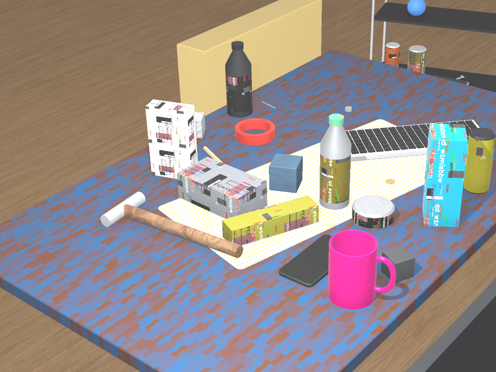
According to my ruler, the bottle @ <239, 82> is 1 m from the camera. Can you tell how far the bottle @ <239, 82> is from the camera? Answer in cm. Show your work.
Depth = 100.0 cm (given)
Answer: 100.0 cm
